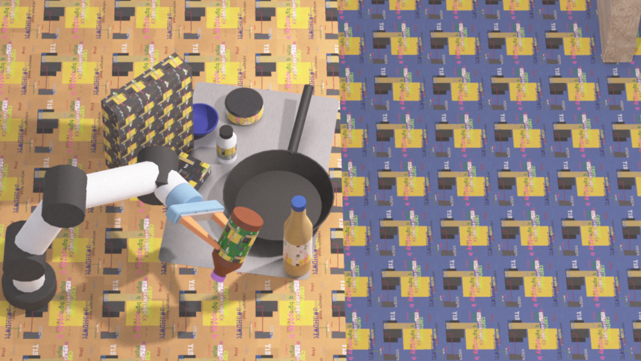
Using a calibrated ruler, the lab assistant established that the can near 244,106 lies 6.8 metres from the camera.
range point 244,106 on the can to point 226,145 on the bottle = 0.17 metres
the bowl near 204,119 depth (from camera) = 6.82 metres
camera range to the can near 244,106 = 6.8 metres
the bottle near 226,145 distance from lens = 6.67 metres
